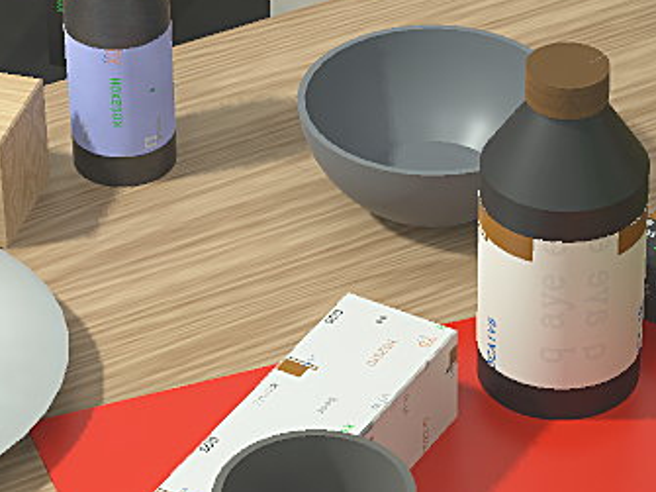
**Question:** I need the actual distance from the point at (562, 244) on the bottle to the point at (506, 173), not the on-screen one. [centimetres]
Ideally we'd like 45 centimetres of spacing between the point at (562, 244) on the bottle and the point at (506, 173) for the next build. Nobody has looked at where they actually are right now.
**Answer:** Straight line: 3 centimetres.

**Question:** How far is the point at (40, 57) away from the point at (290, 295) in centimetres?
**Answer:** Around 120 centimetres, point to point.

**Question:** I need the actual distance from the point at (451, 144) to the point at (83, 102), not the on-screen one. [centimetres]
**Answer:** It's about 15 centimetres.

